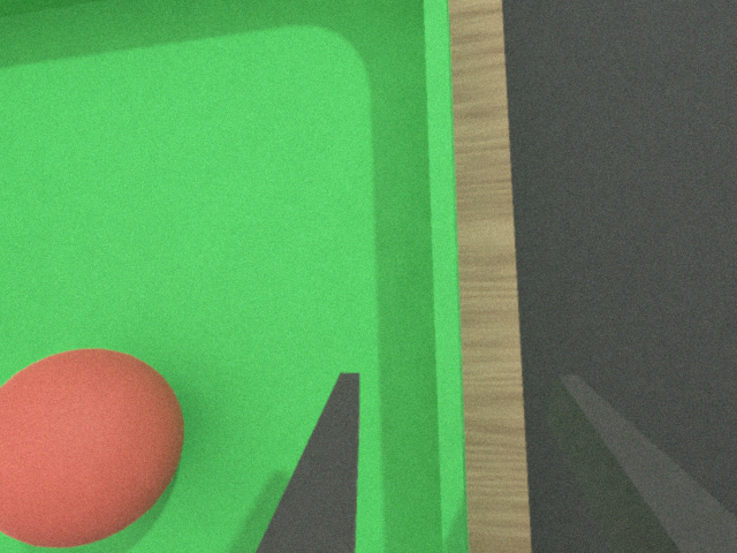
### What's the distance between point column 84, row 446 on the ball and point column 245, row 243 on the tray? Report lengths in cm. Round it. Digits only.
8

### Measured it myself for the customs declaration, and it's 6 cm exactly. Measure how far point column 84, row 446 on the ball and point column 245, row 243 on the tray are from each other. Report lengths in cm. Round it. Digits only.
6

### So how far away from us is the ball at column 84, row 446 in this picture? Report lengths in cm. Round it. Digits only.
10

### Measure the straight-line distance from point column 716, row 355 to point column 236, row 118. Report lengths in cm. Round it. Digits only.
13

